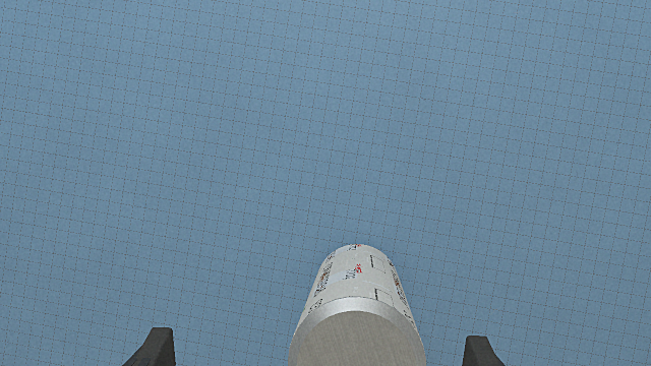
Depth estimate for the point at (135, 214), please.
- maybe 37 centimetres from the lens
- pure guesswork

32.2 centimetres.

